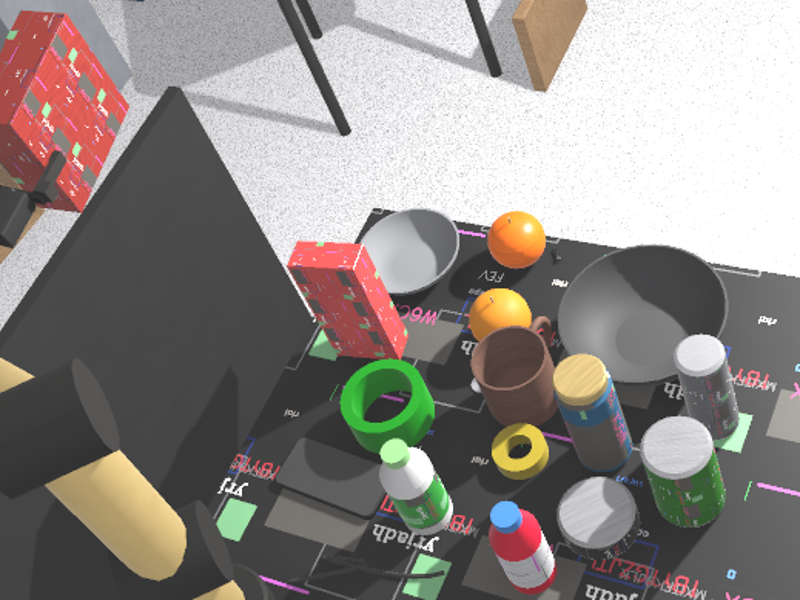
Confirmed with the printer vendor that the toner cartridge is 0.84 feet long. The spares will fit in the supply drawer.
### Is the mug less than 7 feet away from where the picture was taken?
Yes

